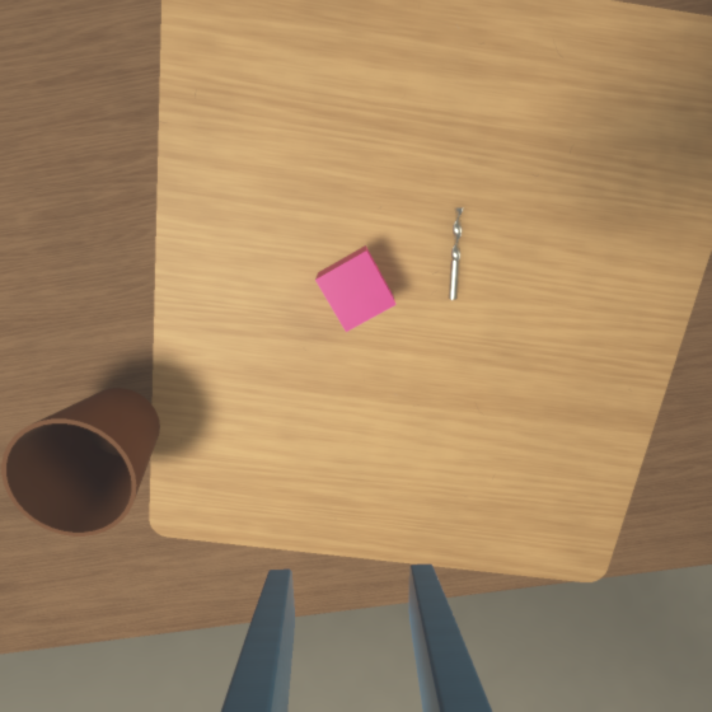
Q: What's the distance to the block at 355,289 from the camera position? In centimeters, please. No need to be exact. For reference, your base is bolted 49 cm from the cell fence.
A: about 38 cm
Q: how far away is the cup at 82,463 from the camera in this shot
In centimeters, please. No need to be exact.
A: about 43 cm
